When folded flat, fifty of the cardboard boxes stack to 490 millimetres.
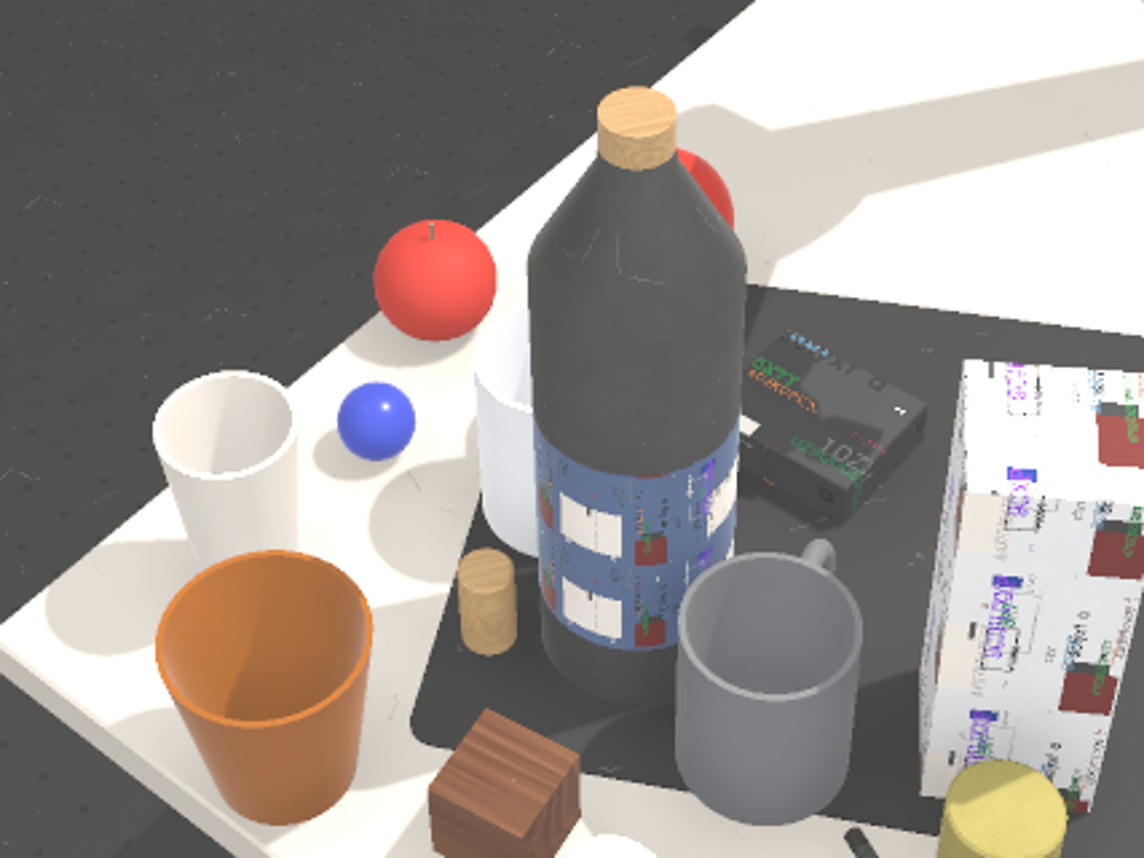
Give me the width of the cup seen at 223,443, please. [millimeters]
58 millimetres
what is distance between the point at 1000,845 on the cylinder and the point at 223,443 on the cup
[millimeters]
395 millimetres
